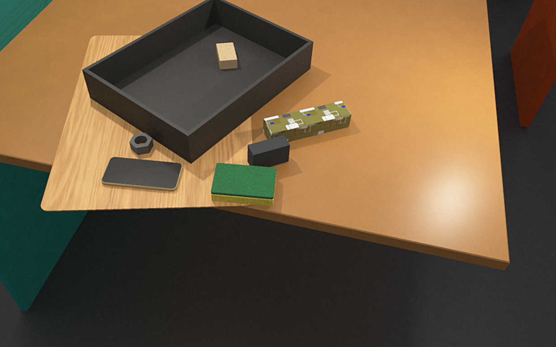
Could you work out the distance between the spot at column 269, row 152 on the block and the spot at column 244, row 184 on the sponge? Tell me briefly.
Roughly 3.3 in.
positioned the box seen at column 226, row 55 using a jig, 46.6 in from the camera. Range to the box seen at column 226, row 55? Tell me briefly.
The depth is 46.6 in.
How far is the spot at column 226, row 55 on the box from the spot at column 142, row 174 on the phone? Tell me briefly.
14.9 in
